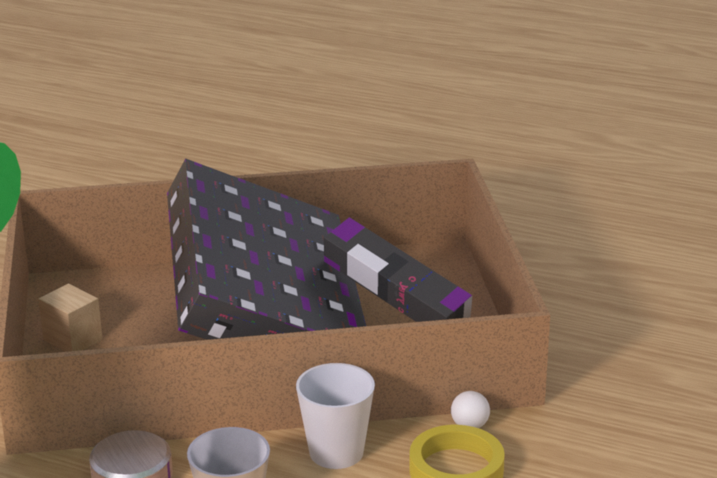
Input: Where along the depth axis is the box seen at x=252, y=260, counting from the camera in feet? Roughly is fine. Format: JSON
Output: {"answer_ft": 6}
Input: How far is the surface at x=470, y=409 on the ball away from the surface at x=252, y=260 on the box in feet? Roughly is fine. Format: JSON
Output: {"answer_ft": 1}
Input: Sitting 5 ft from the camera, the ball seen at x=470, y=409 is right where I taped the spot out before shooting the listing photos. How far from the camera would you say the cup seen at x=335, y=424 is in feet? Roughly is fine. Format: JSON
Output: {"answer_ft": 5}
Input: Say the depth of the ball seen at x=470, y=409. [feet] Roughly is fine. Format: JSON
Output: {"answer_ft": 5}
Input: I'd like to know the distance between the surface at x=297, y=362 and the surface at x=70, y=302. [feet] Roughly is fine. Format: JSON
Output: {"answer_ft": 1}
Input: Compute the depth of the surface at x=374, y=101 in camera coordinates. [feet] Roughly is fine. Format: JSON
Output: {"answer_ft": 7}
